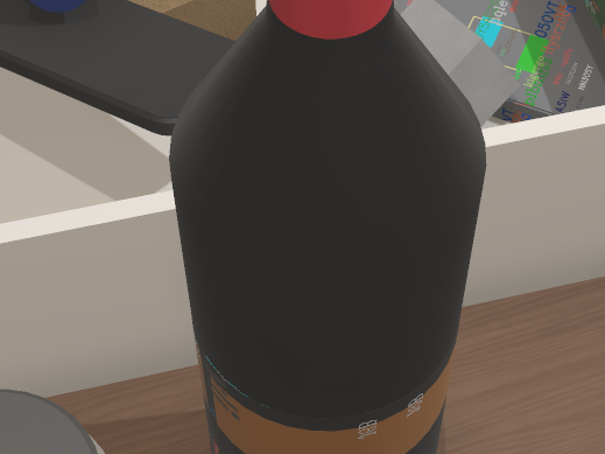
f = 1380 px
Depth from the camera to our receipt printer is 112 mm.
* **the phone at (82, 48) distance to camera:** 605 mm
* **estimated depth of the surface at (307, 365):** 396 mm
